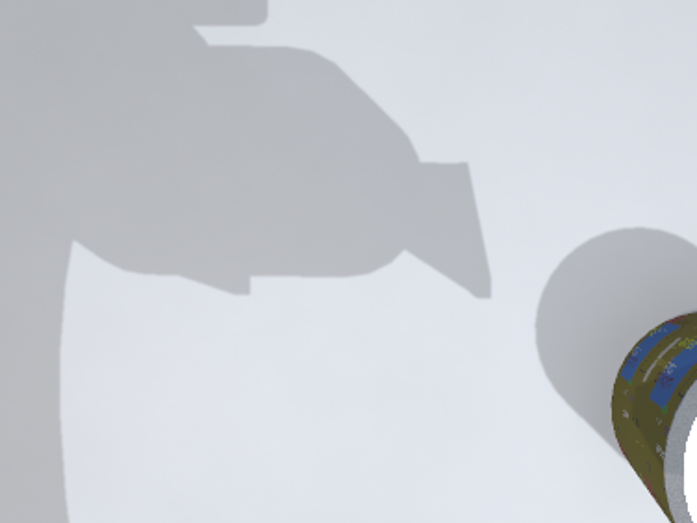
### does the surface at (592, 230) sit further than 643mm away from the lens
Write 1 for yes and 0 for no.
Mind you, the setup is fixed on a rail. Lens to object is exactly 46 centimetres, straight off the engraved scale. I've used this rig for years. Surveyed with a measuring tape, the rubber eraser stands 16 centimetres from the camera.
0

